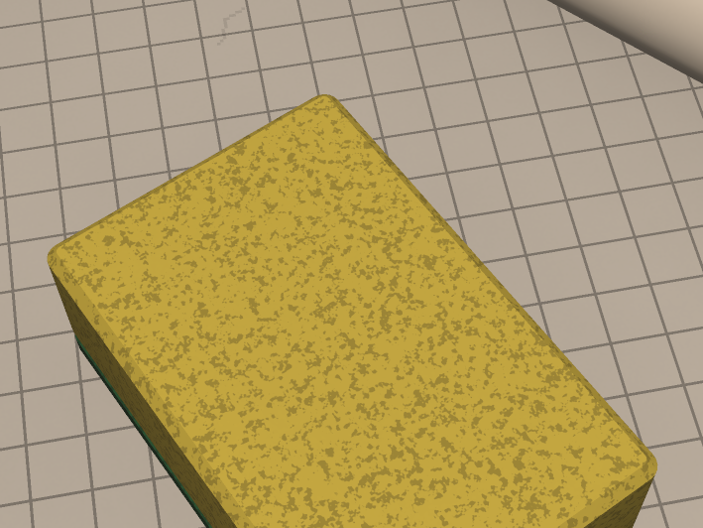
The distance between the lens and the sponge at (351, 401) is 23.7 cm.
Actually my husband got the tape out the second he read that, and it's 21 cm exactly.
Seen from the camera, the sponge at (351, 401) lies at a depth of 21 cm.
